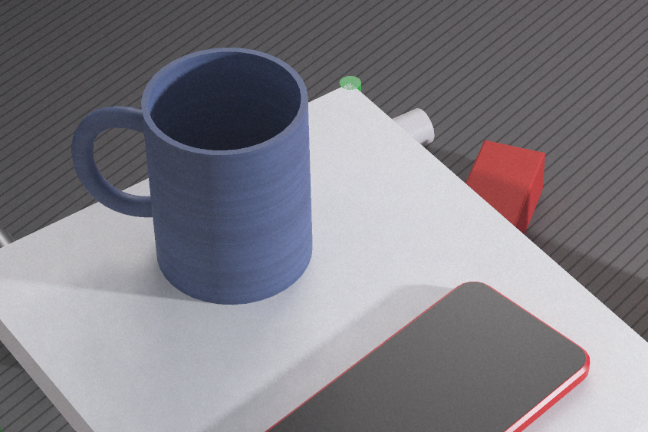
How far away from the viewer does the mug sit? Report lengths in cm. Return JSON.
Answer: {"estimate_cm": 89.7}
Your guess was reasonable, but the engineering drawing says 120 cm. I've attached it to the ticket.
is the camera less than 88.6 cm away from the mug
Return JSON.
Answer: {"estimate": false}
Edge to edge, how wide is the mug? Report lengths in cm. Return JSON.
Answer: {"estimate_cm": 14.6}
